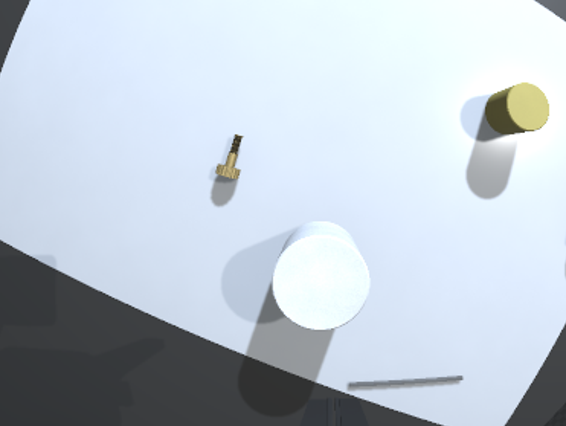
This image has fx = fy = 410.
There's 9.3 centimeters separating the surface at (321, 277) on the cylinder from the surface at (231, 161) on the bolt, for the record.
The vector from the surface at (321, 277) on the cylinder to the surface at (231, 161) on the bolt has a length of 9.3 centimeters.
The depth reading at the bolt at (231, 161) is 24.5 centimeters.
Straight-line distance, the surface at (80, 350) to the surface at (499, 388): 31.9 centimeters.
